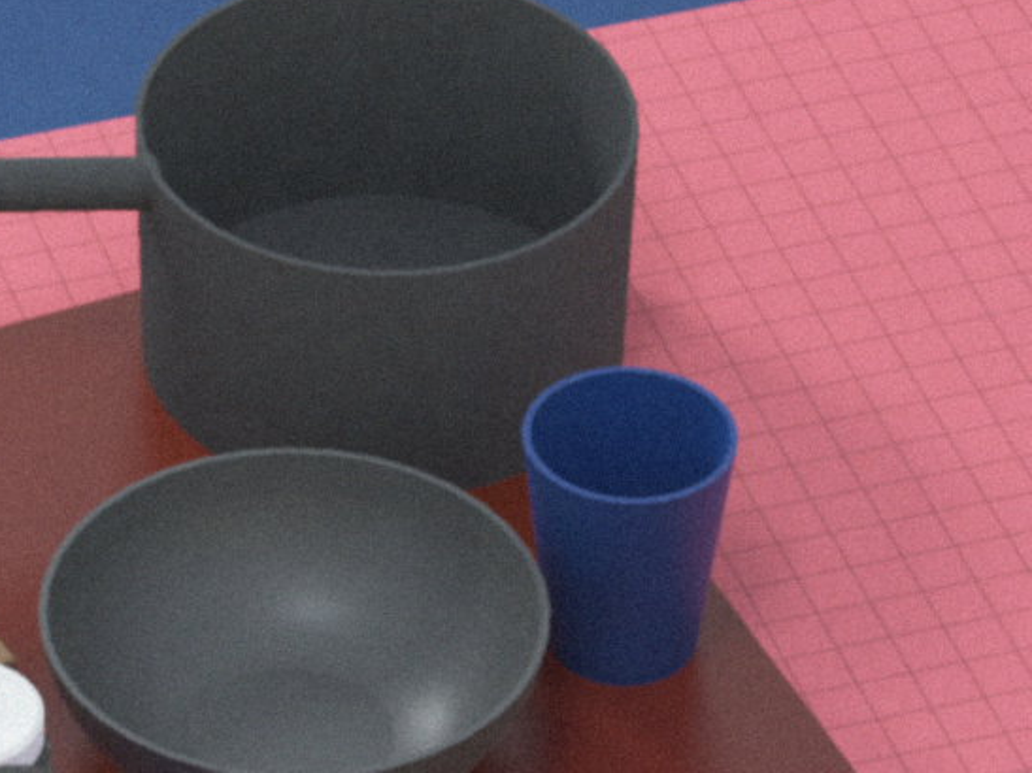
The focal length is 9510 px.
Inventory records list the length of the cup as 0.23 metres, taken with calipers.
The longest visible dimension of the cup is 0.23 metres.
